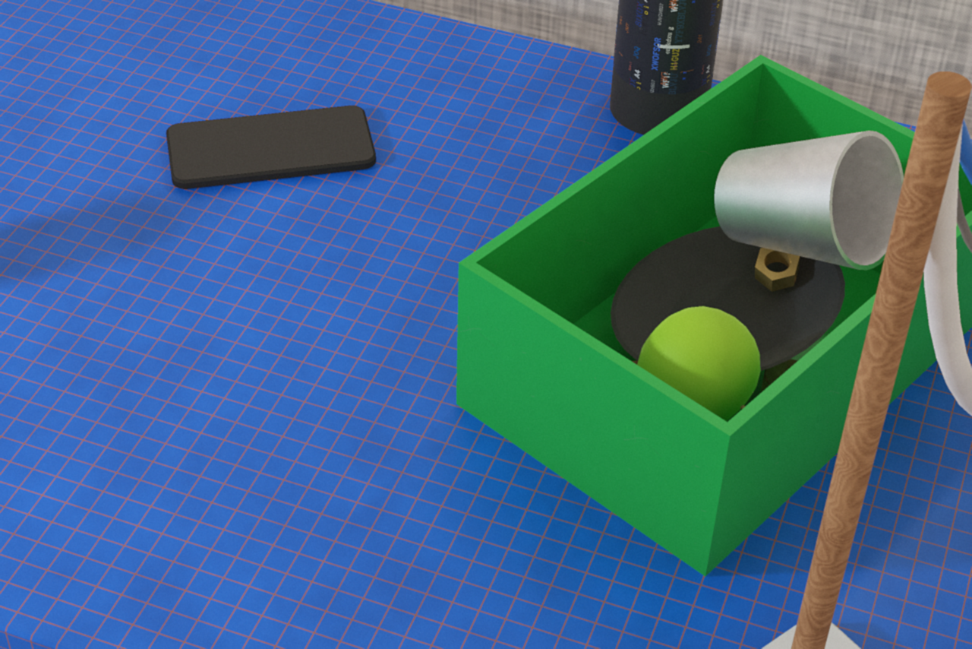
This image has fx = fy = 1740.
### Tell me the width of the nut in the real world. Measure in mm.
26

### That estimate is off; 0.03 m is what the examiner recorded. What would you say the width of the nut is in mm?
30

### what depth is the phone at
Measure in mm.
1491

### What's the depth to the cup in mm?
1217

